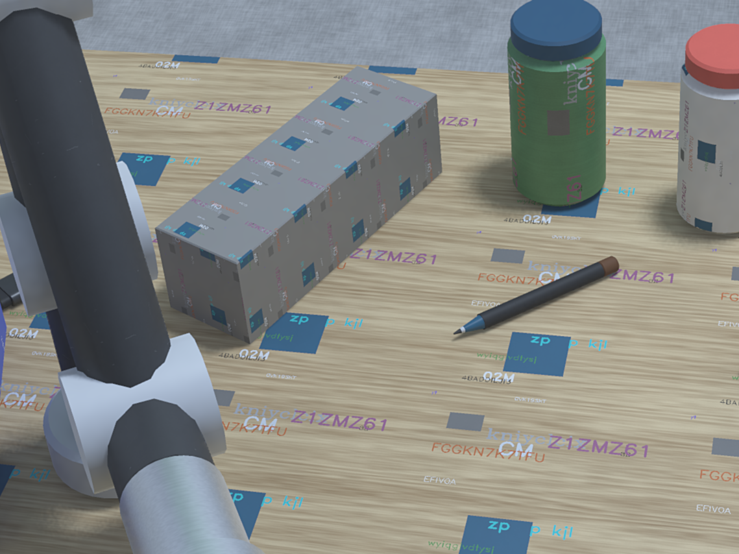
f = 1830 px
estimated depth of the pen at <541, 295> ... 117 centimeters
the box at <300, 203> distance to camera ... 117 centimeters
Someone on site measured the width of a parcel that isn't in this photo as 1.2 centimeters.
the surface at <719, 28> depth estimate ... 117 centimeters
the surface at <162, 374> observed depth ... 96 centimeters
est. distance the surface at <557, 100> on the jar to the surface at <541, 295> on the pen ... 13 centimeters
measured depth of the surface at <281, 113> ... 137 centimeters
